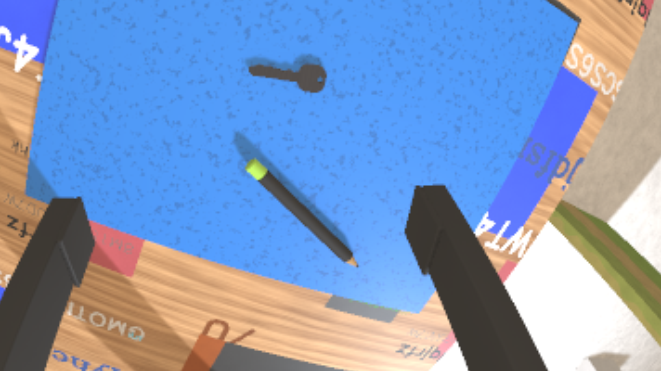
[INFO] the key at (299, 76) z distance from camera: 280 mm
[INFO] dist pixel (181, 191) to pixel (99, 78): 103 mm
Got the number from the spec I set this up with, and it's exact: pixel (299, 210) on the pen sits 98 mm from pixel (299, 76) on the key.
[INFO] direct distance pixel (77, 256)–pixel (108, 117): 205 mm
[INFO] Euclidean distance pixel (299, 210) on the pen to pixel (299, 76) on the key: 98 mm
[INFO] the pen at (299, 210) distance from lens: 319 mm
